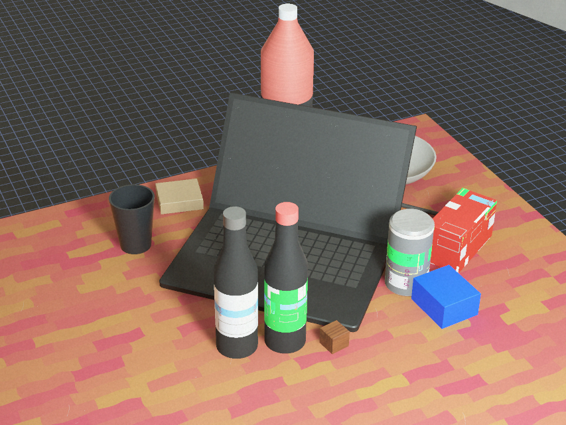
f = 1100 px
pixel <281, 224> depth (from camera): 4.7 ft.
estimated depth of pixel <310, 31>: 13.4 ft.
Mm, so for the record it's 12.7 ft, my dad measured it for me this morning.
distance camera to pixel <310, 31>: 12.7 ft.
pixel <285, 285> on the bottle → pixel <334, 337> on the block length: 0.4 ft.
